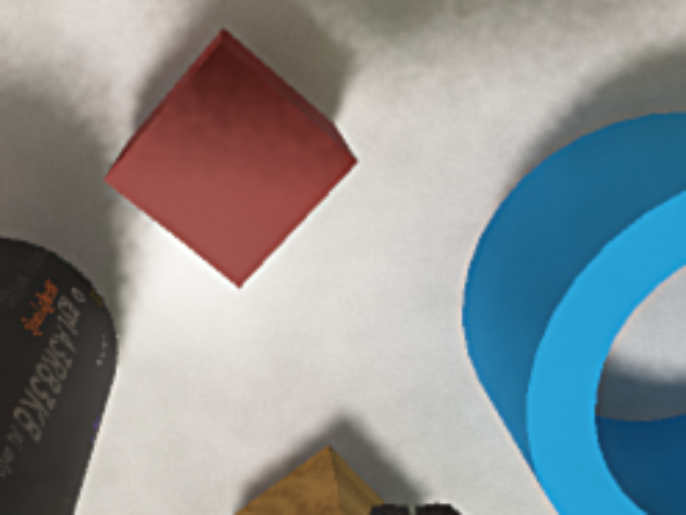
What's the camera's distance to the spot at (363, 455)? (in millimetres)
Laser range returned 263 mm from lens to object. 263 mm
